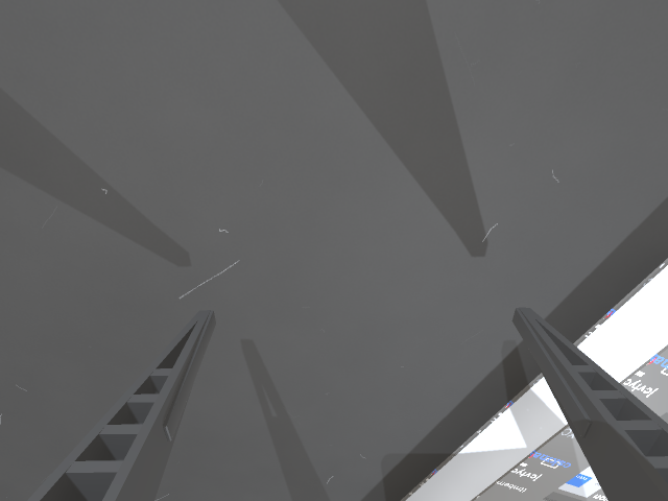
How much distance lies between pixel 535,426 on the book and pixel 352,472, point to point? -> 9.8 cm
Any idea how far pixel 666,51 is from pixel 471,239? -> 7.4 cm
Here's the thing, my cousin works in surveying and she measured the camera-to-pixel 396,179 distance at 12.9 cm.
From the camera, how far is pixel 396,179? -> 12.9 cm
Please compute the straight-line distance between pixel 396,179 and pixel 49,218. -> 11.6 cm
